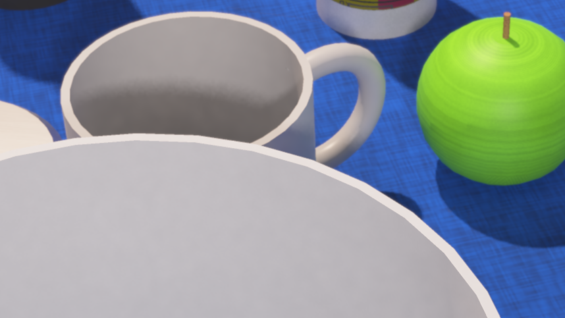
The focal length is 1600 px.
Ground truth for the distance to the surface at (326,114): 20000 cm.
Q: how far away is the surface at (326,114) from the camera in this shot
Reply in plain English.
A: I think there's been a mix-up: it looks like 64.2 cm, not 20000 cm.
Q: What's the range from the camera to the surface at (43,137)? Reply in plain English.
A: 58.3 cm.
